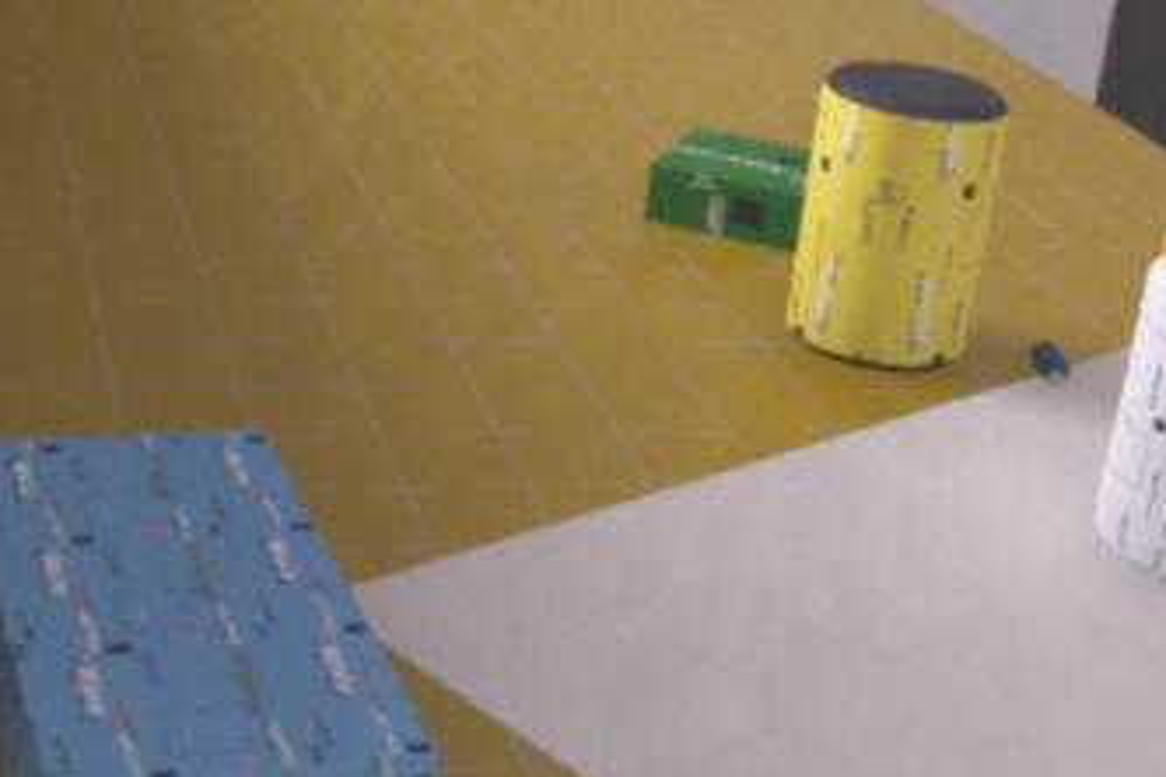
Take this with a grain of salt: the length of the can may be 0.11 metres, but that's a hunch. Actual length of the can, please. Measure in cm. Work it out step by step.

Depth ~ 86.9 cm
Endpoints: (870, 369), (921, 69)
Span in pixels = sqrt((921 - 870)**2 + (369 - 69)**2) = 304 px
Focal length ~ 2190 px
Real span = depth * span in pixels / focal length = 86.9 * 304 / 2190 = 12.1 cm
